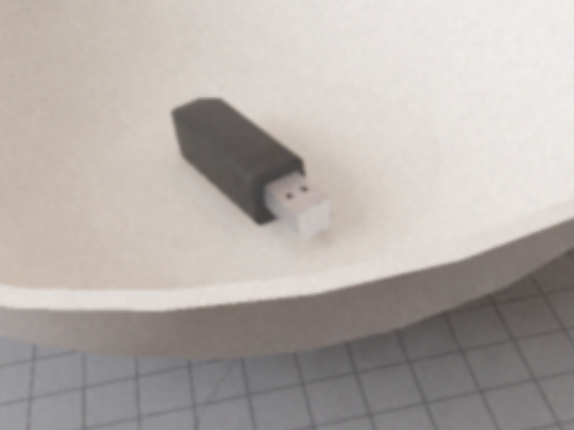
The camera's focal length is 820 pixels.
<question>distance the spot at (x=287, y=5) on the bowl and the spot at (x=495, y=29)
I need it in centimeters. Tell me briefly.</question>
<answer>They're about 5.9 centimeters apart.</answer>
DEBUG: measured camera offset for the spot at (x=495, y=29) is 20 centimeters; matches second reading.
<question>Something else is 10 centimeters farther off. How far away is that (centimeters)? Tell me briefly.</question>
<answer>That comes to 30 centimeters.</answer>
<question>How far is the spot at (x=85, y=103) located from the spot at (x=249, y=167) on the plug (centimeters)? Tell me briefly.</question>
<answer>I get 6.5 centimeters.</answer>
